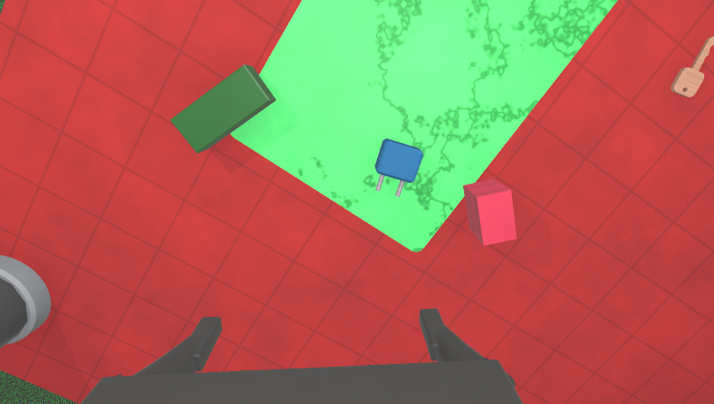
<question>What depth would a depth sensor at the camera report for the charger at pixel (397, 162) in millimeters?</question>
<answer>About 312 millimeters.</answer>
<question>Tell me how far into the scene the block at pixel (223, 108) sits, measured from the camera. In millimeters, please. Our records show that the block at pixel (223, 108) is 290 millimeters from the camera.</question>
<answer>The stated value is 290 millimeters.</answer>
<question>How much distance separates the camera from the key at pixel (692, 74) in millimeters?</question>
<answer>That's 304 millimeters.</answer>
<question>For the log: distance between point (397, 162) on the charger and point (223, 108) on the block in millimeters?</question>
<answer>It comes to 146 millimeters.</answer>
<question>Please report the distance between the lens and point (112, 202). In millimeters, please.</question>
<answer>339 millimeters from the camera.</answer>
